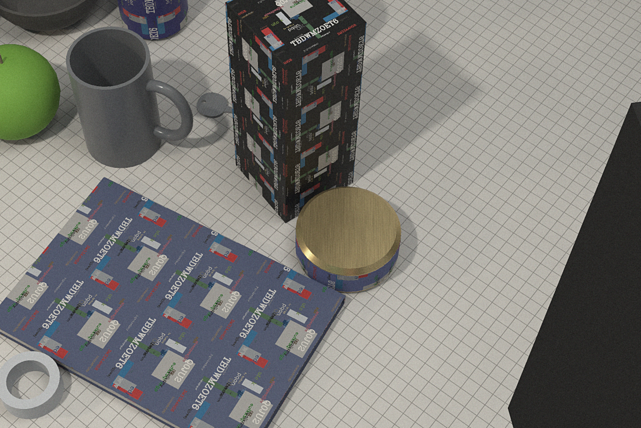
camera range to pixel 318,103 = 32.8 inches.
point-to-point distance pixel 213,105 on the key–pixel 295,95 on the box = 8.3 inches.
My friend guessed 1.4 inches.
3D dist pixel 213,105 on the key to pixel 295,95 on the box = 8.3 inches.
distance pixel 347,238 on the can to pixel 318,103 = 4.7 inches.
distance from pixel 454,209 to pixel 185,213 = 9 inches.
